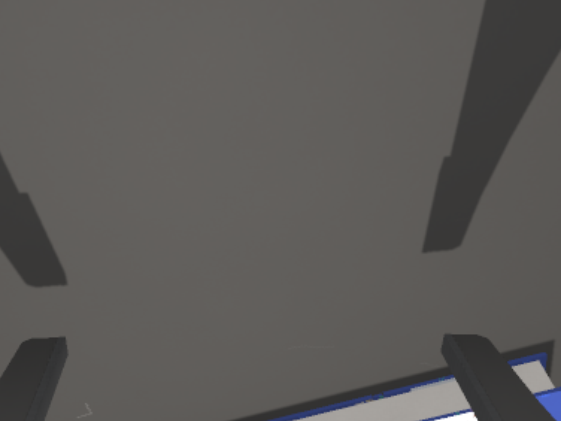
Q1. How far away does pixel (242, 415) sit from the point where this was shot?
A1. approx. 0.158 m

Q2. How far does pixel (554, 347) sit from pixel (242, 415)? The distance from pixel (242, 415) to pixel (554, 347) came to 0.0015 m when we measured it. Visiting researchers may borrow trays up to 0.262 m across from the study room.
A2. 0.0015 m can't be right. It looks like about 0.083 m.

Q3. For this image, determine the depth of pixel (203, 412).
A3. approx. 0.154 m

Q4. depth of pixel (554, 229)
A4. approx. 0.13 m

